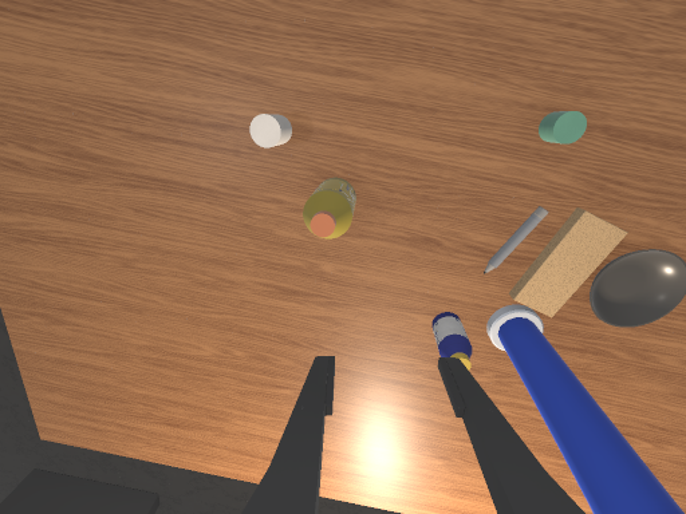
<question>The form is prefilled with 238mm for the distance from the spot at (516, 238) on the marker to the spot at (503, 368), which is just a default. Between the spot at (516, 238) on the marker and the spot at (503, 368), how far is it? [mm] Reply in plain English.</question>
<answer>About 274mm apart.</answer>
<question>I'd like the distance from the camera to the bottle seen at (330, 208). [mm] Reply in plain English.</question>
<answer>About 403mm from the camera.</answer>
